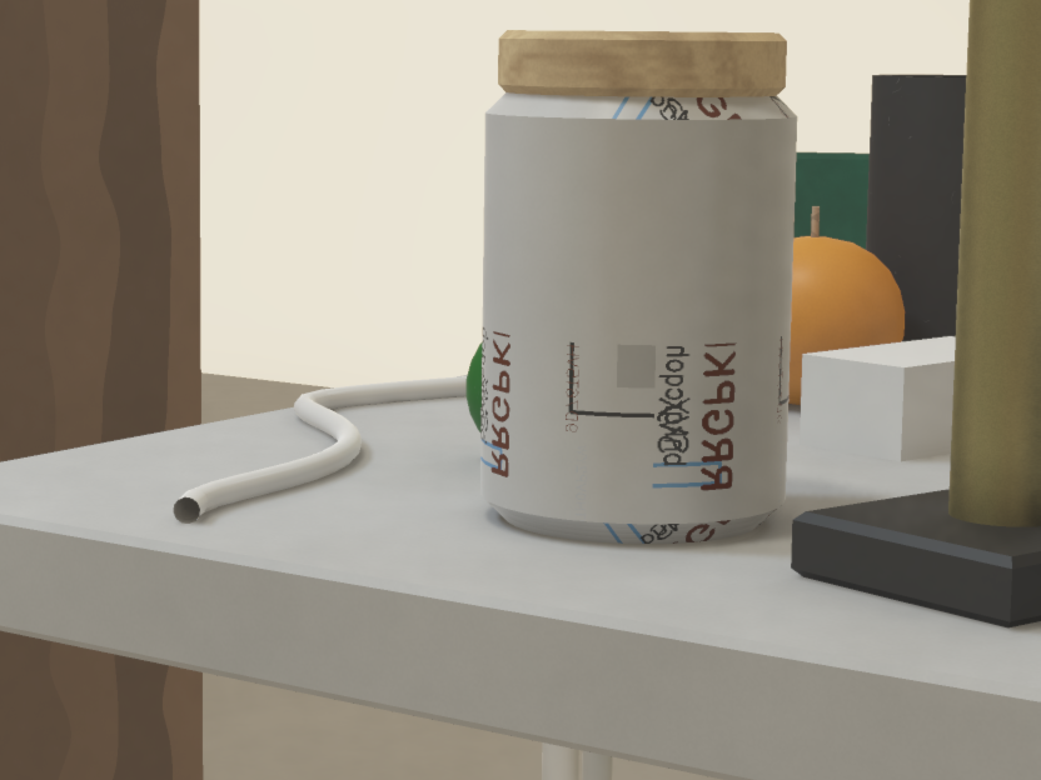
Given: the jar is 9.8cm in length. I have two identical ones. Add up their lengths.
That comes to 19.6cm.

